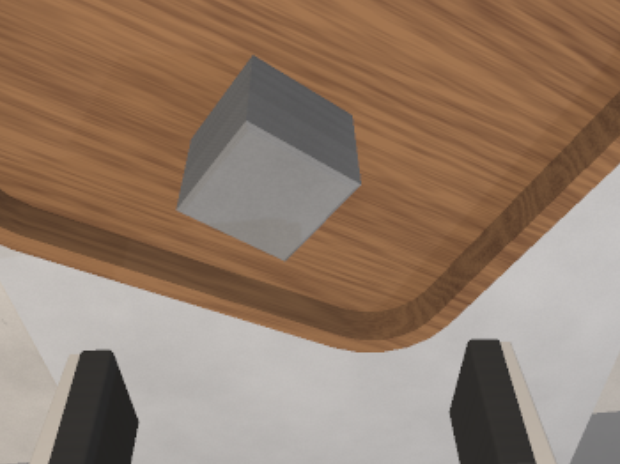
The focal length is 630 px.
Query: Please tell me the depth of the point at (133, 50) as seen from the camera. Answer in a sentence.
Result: The depth is 146 mm.
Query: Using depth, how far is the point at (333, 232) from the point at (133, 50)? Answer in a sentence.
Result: I get 78 mm.
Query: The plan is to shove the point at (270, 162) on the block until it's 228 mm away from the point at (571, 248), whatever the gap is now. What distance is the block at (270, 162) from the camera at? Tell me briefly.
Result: Roughly 133 mm.
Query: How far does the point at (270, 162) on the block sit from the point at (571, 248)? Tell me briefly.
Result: Around 116 mm, point to point.
